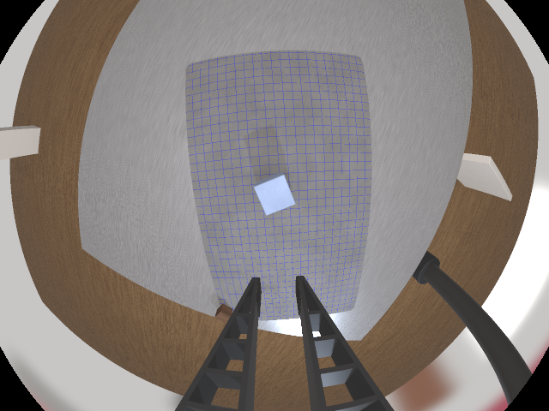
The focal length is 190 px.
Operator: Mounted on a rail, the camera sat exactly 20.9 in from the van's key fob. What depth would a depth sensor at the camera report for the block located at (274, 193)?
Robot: 11.9 in
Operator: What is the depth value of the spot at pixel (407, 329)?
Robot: 60.6 in
